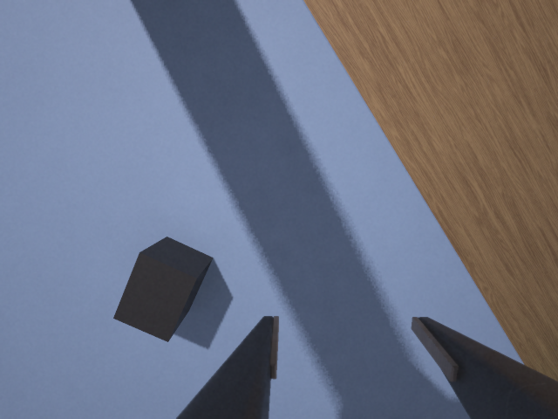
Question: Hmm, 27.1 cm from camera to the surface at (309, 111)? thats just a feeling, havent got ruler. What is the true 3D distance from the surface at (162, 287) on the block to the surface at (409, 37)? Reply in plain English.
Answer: The vector from the surface at (162, 287) on the block to the surface at (409, 37) has a length of 124.2 cm.

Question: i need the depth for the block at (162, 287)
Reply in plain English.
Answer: The block at (162, 287) has a depth from the camera of 20 cm.

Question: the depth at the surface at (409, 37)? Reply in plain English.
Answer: In camera coordinates, the surface at (409, 37) has a depth of 97.9 cm.

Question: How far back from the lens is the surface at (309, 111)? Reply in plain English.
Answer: The camera is separated from the surface at (309, 111) by 22 cm.

